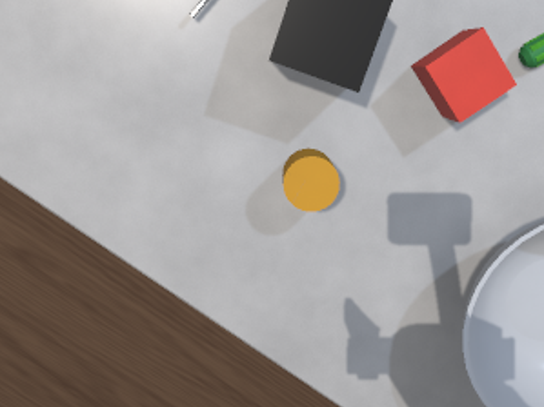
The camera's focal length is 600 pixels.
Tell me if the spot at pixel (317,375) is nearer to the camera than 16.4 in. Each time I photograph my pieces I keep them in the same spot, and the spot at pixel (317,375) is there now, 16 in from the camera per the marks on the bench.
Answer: yep
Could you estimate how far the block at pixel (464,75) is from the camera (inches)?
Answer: 12.7 in
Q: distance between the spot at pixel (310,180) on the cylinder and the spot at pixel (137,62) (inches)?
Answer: 4.9 in
